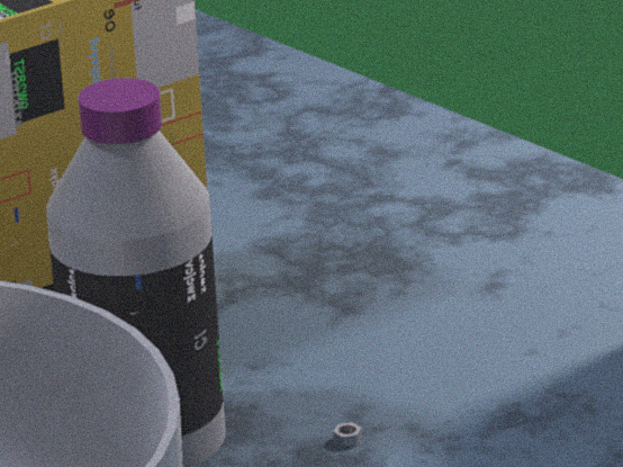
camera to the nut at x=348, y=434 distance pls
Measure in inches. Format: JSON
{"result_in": 46}
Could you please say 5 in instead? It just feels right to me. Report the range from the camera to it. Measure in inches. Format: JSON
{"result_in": 46}
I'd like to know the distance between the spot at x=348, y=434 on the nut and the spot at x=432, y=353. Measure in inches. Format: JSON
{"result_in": 3}
